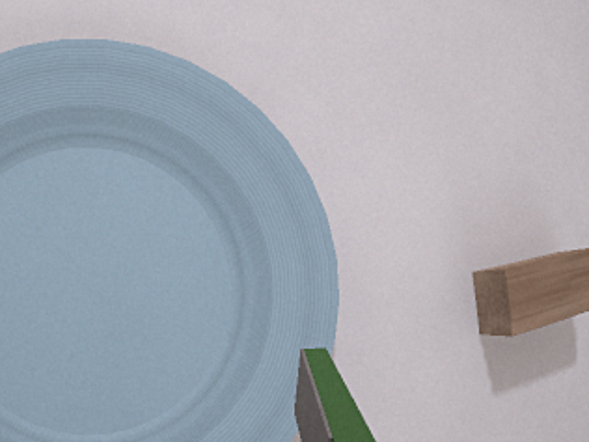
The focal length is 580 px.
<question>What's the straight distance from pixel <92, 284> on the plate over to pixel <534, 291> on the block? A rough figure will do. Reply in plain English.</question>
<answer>That's roughly 0.2 m.</answer>
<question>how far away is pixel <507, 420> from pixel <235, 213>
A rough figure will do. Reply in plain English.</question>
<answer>Around 0.18 m.</answer>
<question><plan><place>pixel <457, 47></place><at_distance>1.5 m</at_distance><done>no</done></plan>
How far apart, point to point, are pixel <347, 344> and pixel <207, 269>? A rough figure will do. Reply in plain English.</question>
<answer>My estimate is 0.07 m.</answer>
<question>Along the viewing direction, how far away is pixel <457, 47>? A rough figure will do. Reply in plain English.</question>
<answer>It's 0.3 m away.</answer>
